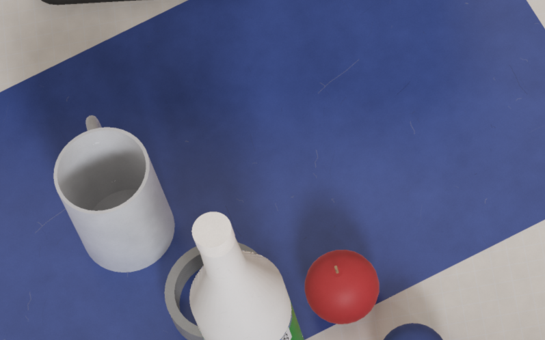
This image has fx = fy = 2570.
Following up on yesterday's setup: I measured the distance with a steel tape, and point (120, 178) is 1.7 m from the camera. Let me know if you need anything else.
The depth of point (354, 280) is 1.6 m.
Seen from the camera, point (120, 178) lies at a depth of 1.7 m.
